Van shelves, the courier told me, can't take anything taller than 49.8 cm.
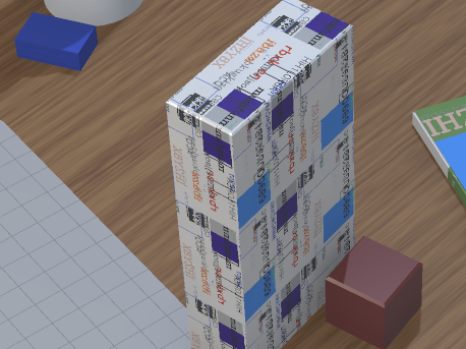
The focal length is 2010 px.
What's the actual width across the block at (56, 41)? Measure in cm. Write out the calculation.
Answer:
Depth ≈ 114.4 cm
Opposite edges: (50, 64), (61, 18)
Size in pixels = √((61 - 50)² + (64 - 18)²) = 47 px
Physical size = depth · size in pixels / focal length = 114.4 · 47 / 2010 = 2.7 cm
